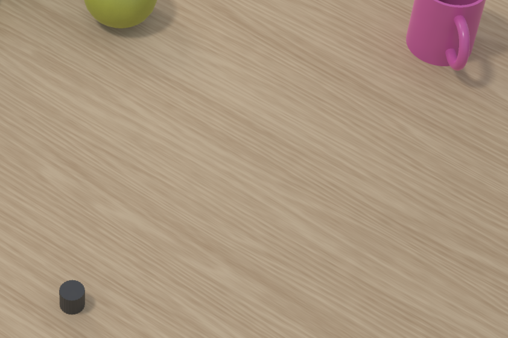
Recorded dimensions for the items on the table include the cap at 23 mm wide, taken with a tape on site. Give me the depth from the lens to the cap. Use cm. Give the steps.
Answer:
Physical size ≈ 2.3 cm (your figure)
Edge pixels: (59, 297), (84, 297)
Size in the image = 84 − 59 = 25 px
Focal length ≈ 1420 px
Depth = focal length × physical size ÷ size in the image = 1420 × 2.3 ÷ 25 = 130.6 cm
